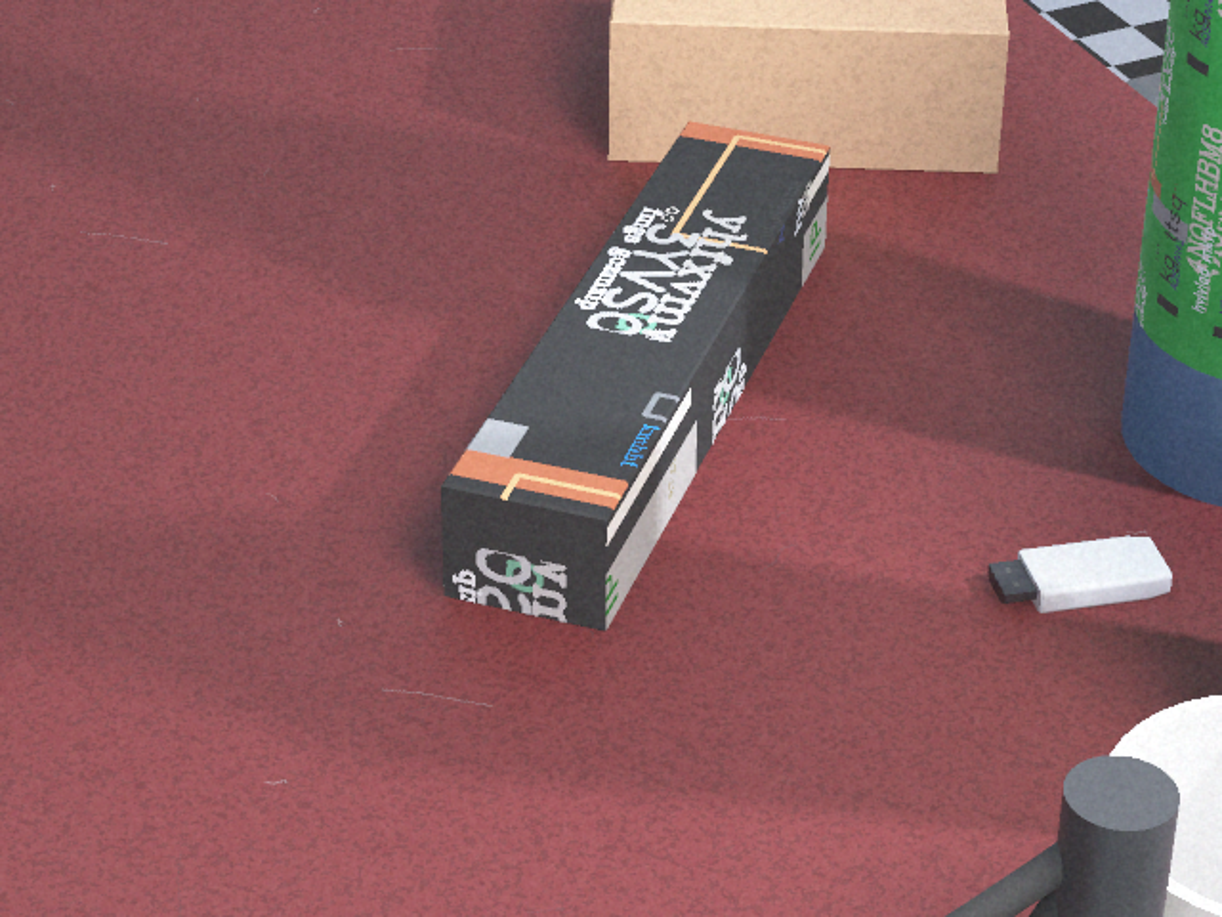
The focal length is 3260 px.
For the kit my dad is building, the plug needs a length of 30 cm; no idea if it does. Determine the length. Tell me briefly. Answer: Approximately 4.6 cm.
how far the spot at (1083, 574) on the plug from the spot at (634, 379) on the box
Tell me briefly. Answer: Roughly 12.9 cm in a straight line.
